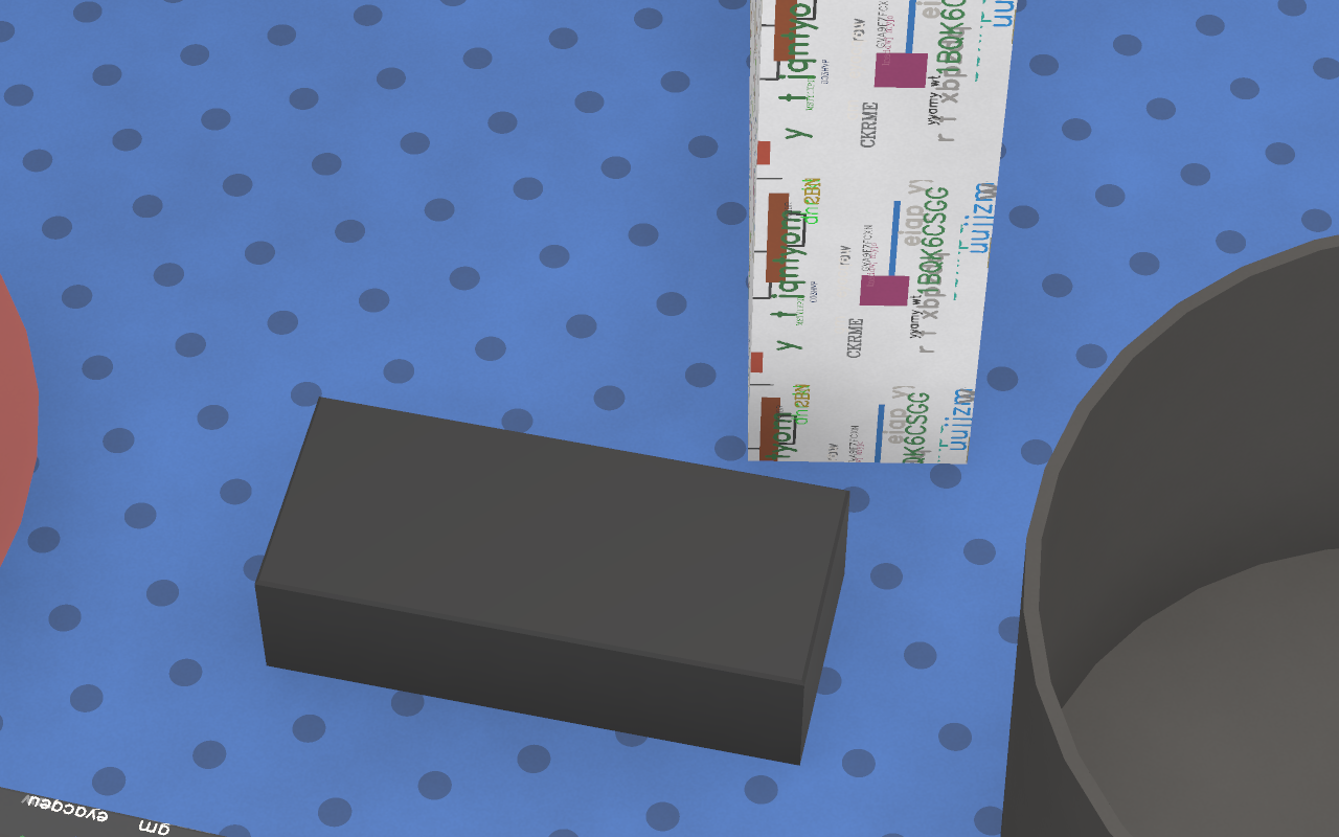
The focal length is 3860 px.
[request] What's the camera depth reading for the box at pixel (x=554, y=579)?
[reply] ~854mm
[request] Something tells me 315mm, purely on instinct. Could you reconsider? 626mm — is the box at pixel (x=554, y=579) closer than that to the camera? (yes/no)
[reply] no
